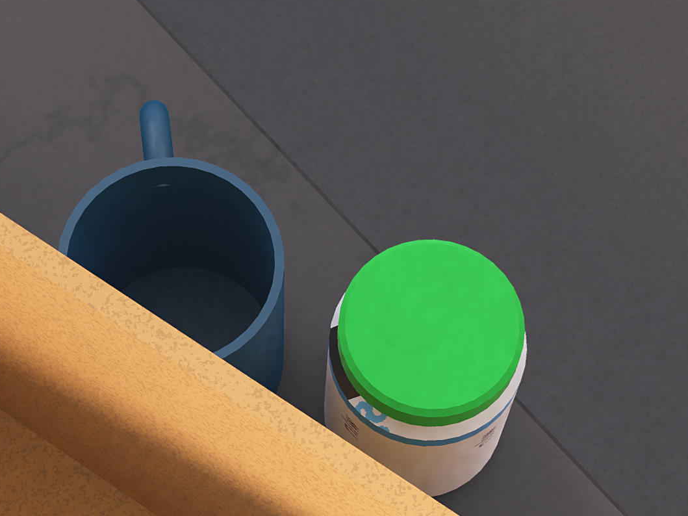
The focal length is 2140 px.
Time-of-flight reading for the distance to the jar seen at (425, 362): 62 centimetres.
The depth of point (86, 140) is 74.5 centimetres.
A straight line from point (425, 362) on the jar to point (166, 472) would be 8.2 centimetres long.
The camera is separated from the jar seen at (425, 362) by 62 centimetres.
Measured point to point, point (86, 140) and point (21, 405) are 11.1 centimetres apart.
